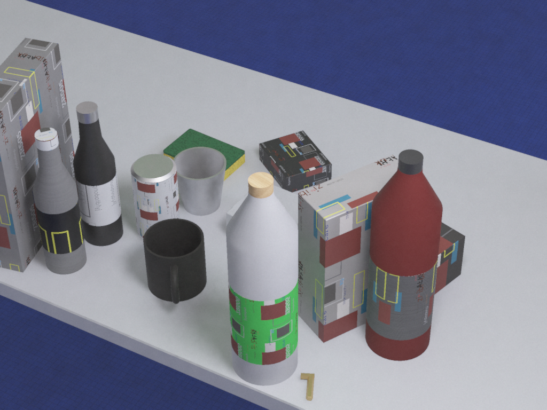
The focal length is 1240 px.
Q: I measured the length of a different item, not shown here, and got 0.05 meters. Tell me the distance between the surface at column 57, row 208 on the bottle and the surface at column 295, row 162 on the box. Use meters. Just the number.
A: 0.41
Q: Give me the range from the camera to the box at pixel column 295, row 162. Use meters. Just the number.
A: 1.93
